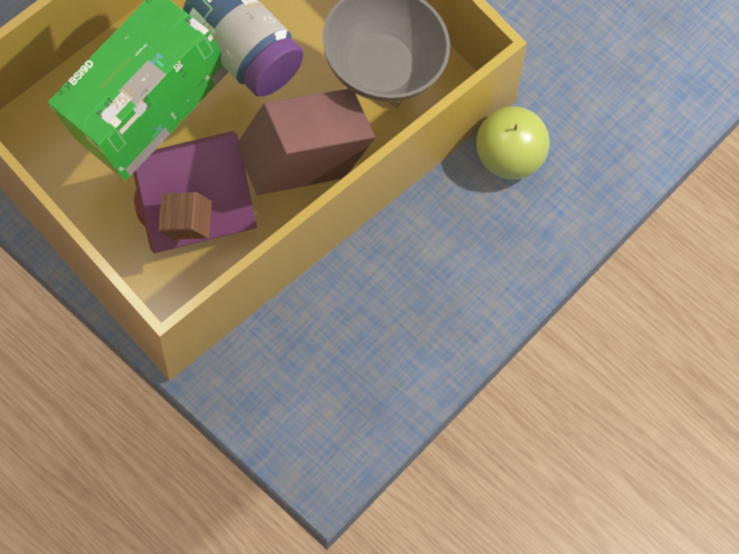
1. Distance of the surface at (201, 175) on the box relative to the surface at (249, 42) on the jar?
13 cm
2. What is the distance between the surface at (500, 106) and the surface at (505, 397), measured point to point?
95 cm
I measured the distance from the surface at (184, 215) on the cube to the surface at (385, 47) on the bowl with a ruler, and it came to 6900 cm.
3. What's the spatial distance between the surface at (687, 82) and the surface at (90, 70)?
54 cm
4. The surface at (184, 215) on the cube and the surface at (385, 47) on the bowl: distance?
About 23 cm, going by the photo. Is 6900 cm a typo?
